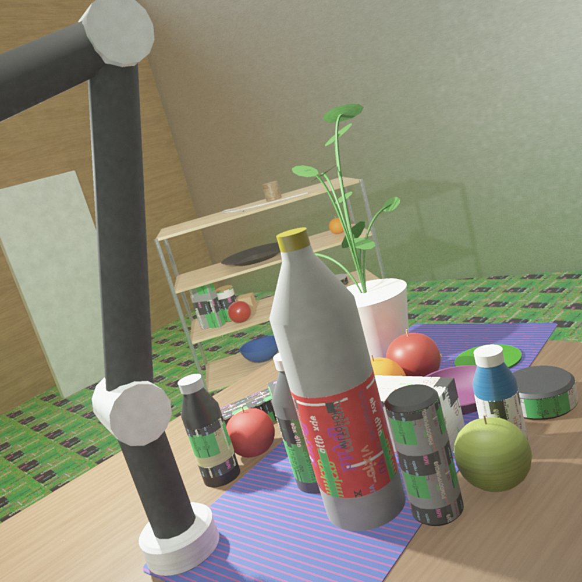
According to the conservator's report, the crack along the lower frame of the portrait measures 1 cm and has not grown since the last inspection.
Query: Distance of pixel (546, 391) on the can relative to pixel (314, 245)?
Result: About 144.4 cm, straight-line.
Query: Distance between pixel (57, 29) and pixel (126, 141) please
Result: roughly 414.3 cm
